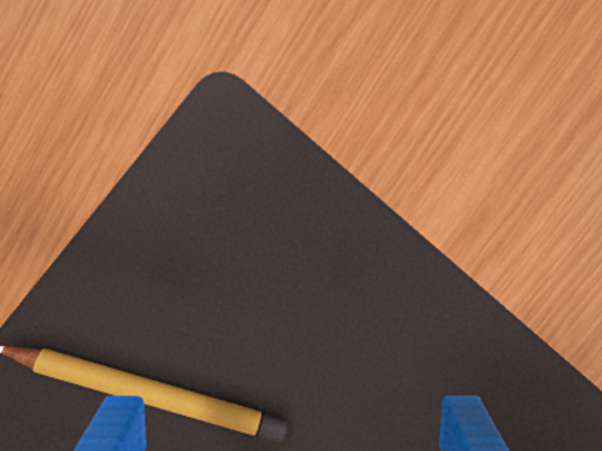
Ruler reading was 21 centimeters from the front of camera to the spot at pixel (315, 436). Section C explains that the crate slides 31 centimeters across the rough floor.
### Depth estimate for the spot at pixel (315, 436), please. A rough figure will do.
21 centimeters

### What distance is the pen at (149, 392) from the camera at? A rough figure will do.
20 centimeters

